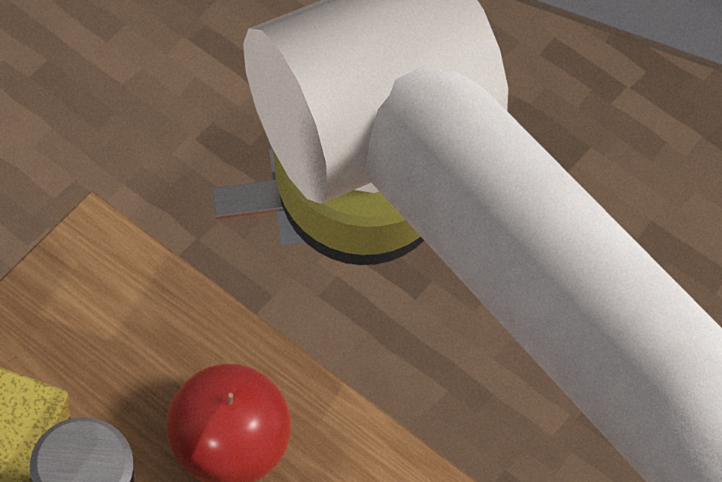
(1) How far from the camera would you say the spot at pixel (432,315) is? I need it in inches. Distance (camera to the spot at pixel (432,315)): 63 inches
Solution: 63 inches
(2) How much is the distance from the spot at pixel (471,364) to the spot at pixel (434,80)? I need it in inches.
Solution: 43.5 inches
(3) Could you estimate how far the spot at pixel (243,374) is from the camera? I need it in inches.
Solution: 34.5 inches
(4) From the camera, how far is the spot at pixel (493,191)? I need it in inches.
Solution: 18.5 inches
